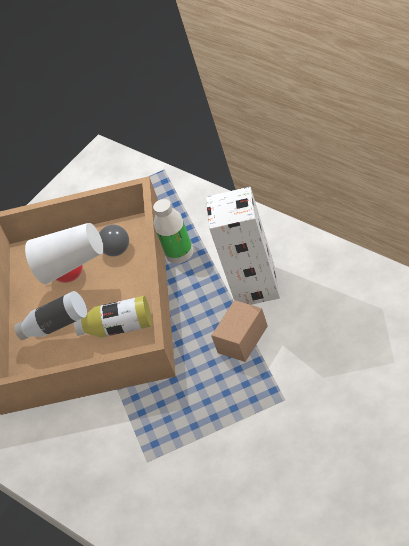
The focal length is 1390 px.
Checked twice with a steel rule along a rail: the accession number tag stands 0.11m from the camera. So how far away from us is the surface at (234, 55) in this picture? approx. 2.75m
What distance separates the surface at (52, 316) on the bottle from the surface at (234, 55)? approx. 0.74m
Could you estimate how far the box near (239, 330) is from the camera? approx. 2.23m
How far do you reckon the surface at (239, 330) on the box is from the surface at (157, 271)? approx. 0.19m
